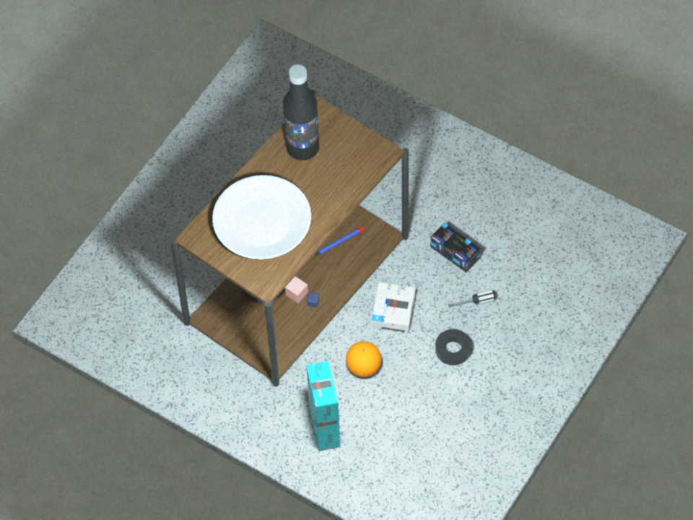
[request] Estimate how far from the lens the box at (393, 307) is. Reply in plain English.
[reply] 433cm from the camera.
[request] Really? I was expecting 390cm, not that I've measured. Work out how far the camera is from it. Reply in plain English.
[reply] Maybe 433cm.
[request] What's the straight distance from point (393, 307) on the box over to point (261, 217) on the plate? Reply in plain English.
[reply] Roughly 36cm.
